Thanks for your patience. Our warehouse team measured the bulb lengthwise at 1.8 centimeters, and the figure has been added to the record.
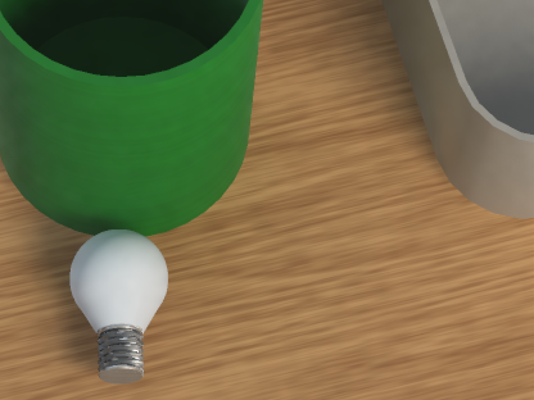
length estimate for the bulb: 1.8 centimeters
